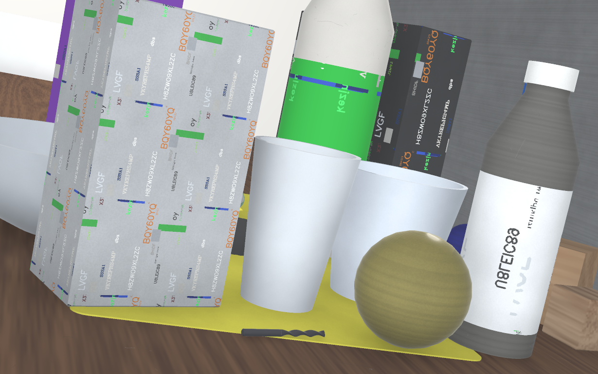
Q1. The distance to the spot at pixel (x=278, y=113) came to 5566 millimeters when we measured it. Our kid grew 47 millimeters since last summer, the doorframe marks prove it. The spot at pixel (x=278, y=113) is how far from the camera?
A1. 5566 millimeters

